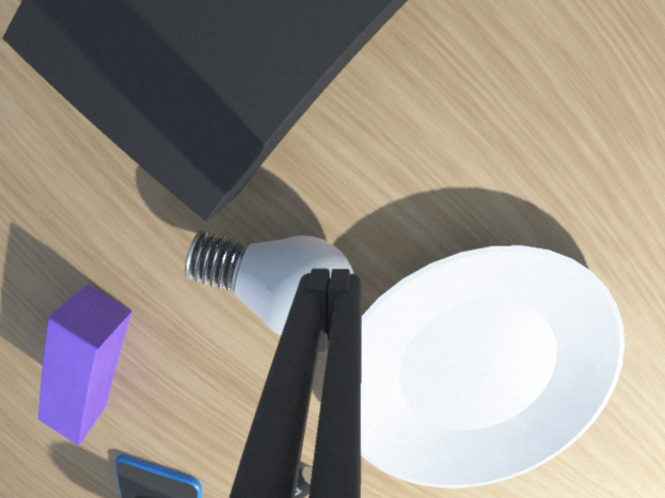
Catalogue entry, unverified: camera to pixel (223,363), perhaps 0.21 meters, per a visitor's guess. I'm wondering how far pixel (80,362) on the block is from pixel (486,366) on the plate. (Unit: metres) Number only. 0.237
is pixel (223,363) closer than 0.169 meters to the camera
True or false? False.
